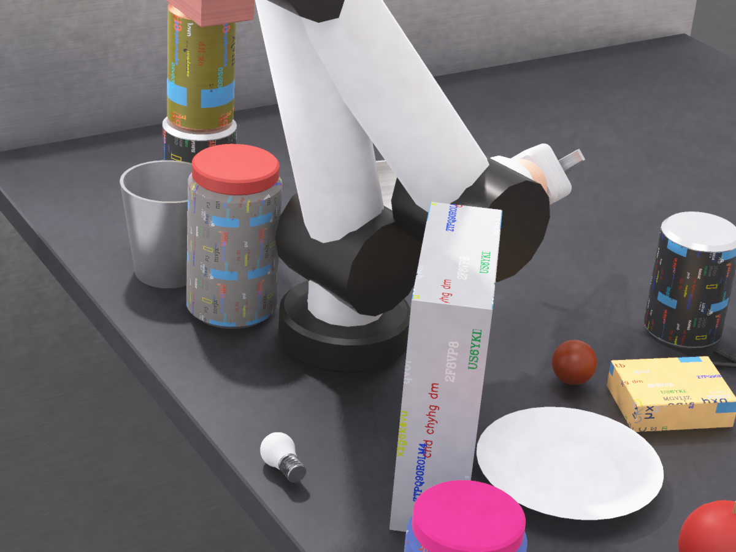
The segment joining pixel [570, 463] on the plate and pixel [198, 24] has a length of 1.7 feet.
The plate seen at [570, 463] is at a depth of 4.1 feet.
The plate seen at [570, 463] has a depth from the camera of 4.1 feet.
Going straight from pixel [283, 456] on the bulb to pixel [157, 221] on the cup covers 1 foot.
